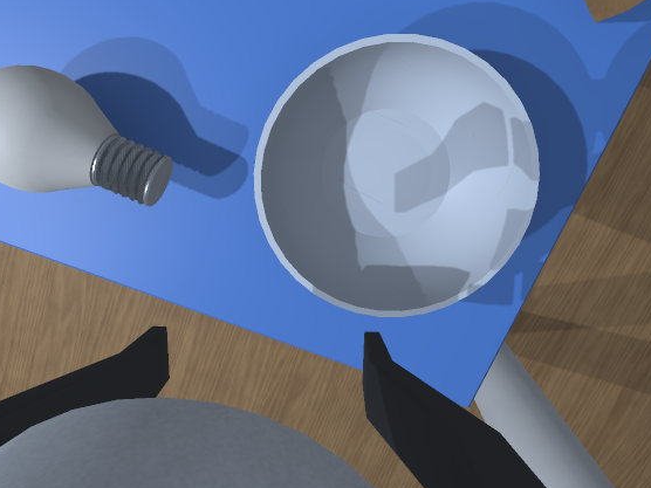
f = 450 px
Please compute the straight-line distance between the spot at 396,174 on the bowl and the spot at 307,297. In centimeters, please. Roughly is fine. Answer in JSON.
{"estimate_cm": 8}
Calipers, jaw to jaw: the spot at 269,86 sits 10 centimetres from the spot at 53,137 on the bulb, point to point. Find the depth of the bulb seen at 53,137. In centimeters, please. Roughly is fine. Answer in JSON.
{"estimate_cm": 19}
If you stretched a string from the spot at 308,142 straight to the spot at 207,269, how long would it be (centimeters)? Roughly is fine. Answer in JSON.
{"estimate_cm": 9}
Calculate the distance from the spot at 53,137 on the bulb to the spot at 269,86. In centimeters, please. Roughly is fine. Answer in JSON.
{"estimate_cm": 10}
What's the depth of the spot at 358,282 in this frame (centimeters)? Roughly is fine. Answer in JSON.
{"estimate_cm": 22}
